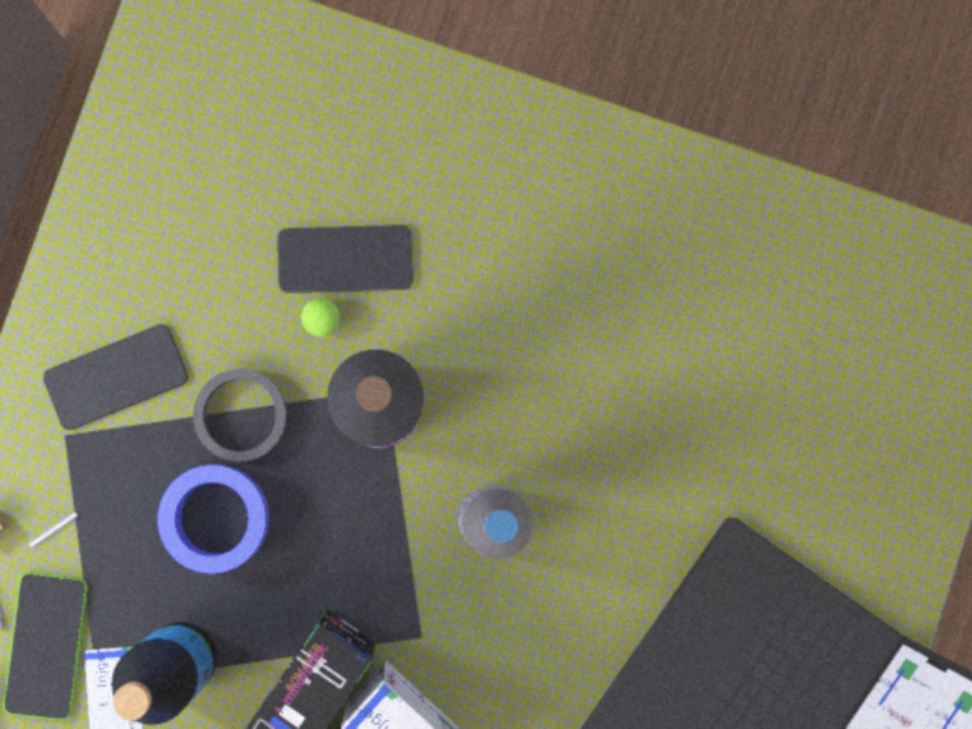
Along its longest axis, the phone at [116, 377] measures 14 cm.
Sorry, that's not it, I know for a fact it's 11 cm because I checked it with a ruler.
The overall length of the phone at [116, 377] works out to 11 cm.
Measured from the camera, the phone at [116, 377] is 126 cm away.
